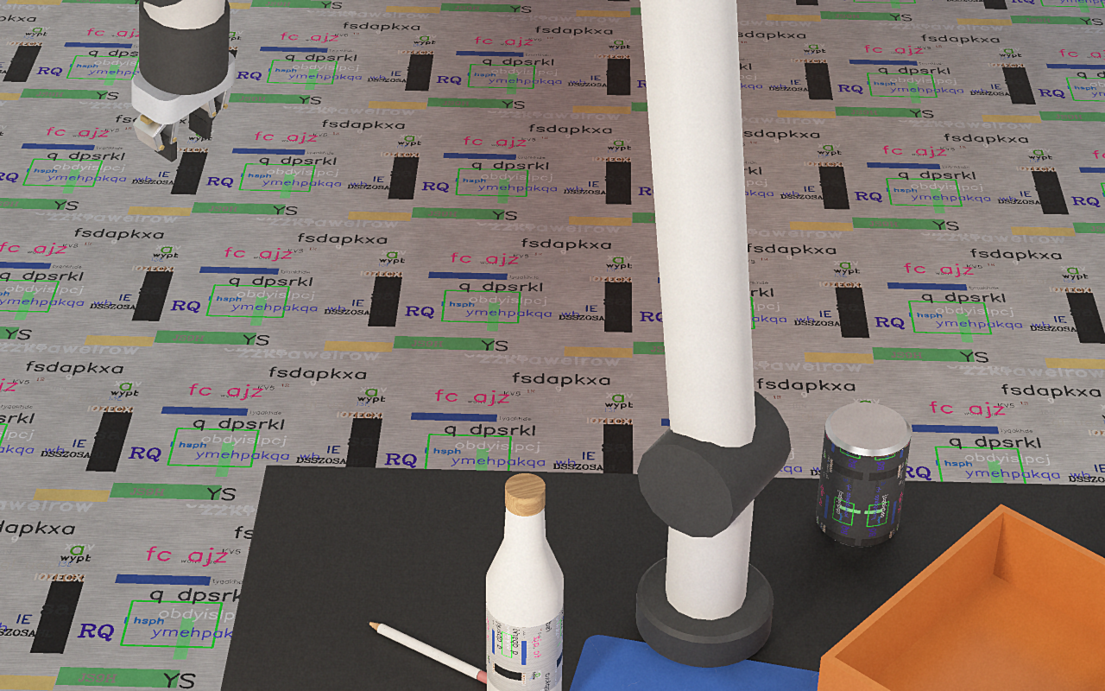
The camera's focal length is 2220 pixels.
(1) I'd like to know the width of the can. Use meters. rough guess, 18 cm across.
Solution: 0.07 m.
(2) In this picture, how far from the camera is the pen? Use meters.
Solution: 1.83 m.
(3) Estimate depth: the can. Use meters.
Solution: 1.9 m.
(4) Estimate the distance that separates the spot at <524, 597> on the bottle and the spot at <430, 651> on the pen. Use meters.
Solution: 0.18 m.
